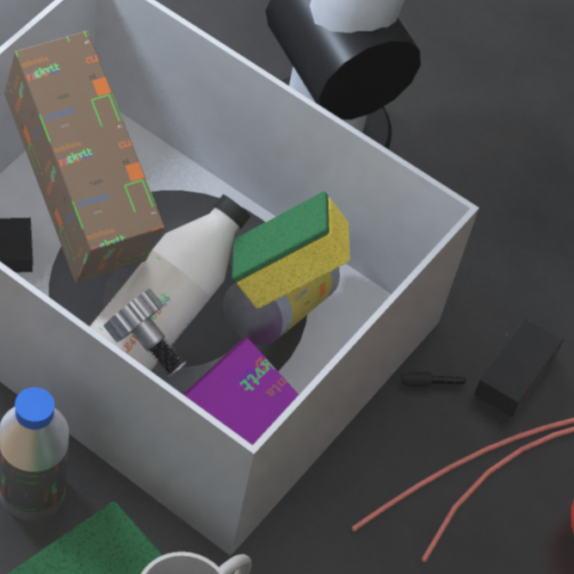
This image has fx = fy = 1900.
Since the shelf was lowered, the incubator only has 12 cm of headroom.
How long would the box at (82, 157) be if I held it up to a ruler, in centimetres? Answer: 19 cm
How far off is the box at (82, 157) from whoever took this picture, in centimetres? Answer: 149 cm
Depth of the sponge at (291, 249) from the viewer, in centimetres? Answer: 150 cm
